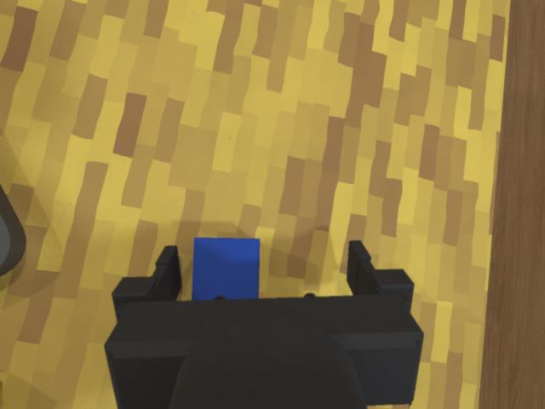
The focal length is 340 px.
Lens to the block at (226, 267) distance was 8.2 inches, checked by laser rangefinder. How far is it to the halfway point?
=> 4.1 inches.
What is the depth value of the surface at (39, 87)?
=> 9.4 inches.
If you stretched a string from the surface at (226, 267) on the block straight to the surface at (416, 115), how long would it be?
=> 8.1 inches.
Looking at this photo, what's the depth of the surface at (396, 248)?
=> 10.8 inches.
